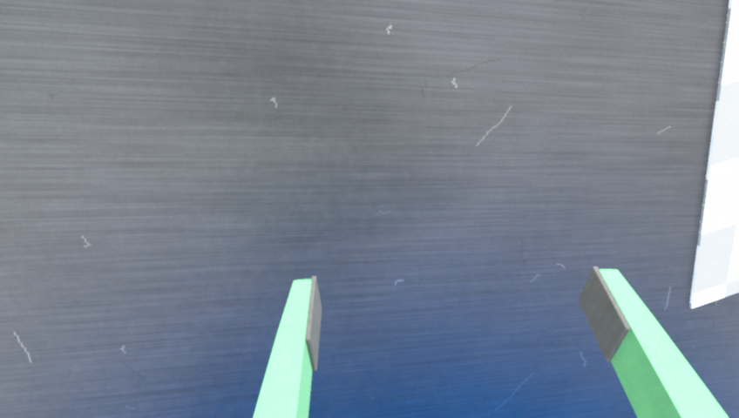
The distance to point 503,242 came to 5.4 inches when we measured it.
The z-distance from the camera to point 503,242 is 5.4 inches.
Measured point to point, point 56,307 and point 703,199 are 7.8 inches apart.
